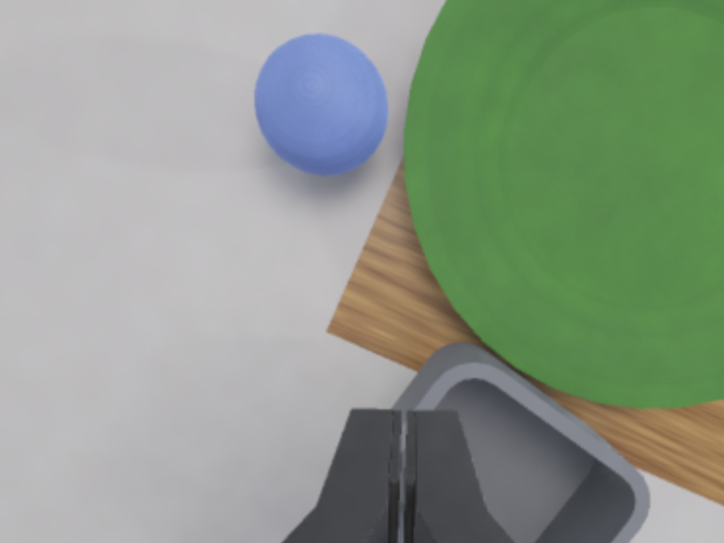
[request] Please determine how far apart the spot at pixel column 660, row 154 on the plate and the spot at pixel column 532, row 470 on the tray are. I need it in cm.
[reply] 17 centimeters
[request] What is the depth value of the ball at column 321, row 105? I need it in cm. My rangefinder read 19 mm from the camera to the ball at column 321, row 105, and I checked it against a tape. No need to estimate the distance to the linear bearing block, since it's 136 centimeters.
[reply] Roughly 19 centimeters. The 19 mm figure must have the wrong number or unit.
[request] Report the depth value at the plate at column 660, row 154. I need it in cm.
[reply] 23 centimeters
